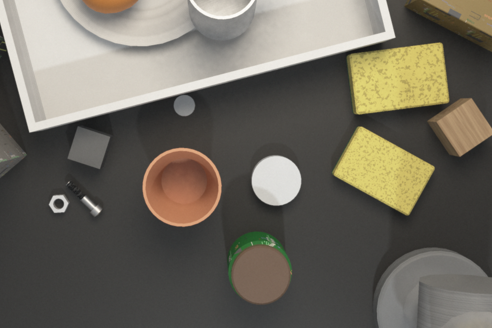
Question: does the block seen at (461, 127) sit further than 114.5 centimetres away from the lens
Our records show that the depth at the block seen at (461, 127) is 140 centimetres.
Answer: Yep

